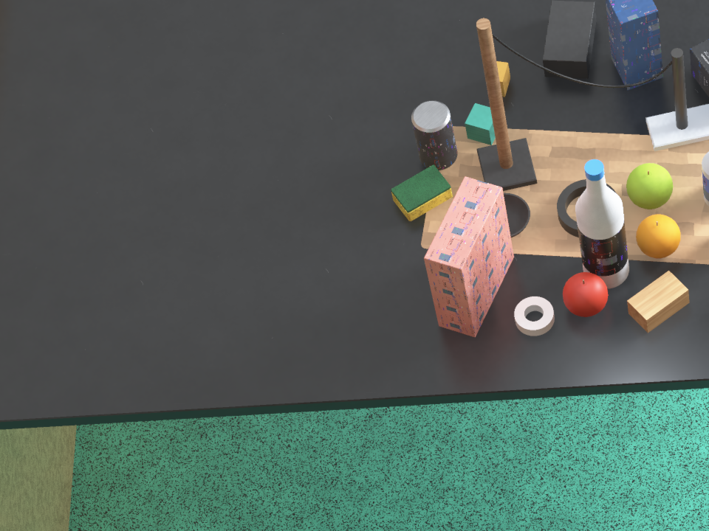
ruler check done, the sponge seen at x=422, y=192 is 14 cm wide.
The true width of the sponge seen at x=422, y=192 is 14 cm.
